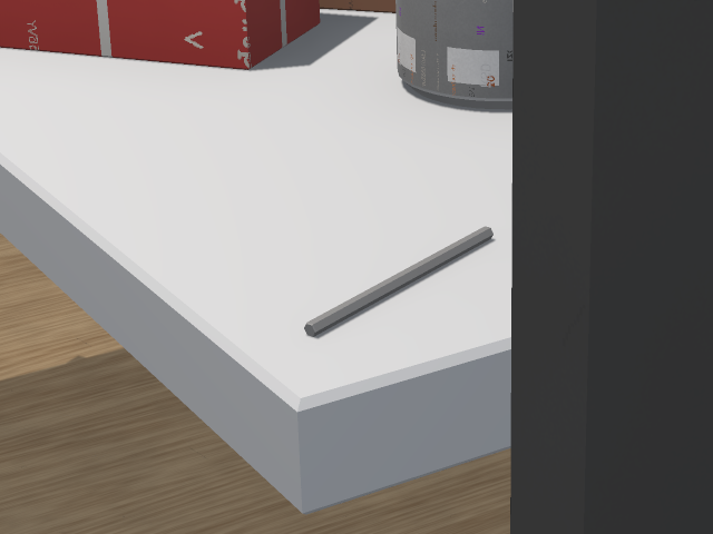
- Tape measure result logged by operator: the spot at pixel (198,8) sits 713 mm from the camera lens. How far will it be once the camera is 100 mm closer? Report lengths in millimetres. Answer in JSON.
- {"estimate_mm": 613}
